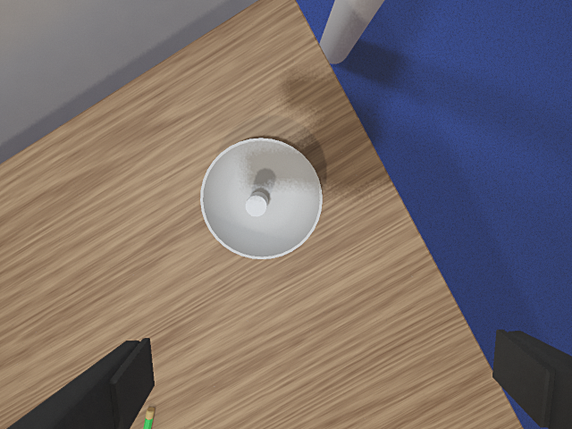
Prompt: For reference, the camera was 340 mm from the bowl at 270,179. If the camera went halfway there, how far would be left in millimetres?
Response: 170 mm

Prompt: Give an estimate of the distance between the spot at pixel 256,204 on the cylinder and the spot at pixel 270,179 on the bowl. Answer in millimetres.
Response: 44 mm

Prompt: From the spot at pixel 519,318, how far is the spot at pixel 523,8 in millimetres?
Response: 805 mm

